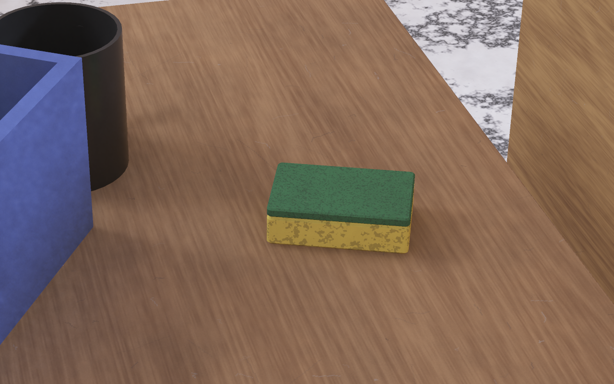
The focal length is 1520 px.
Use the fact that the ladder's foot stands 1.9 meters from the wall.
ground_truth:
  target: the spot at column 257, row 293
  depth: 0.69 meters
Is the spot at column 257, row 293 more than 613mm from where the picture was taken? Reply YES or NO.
YES.
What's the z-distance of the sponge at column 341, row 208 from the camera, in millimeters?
714mm.
